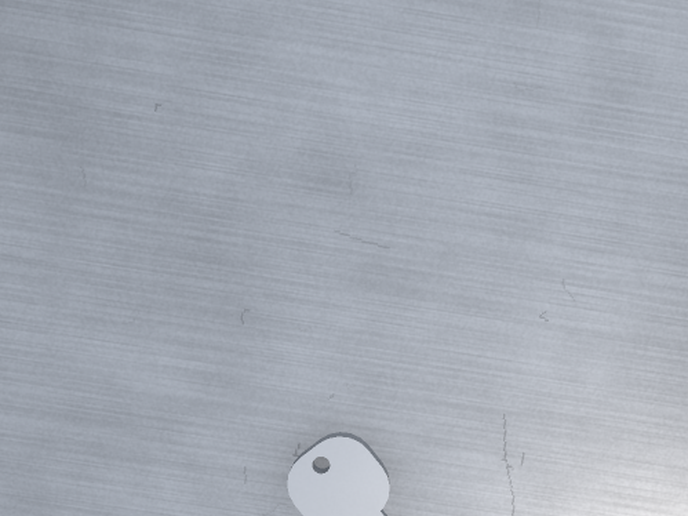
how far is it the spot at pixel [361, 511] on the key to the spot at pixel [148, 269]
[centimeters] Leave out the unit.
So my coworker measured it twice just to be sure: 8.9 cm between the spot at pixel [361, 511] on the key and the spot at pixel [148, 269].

8.9

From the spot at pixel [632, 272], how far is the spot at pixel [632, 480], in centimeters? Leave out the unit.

5.9

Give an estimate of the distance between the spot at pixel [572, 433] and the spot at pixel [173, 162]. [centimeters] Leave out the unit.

13.3

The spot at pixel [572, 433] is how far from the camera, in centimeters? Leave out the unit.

22.7

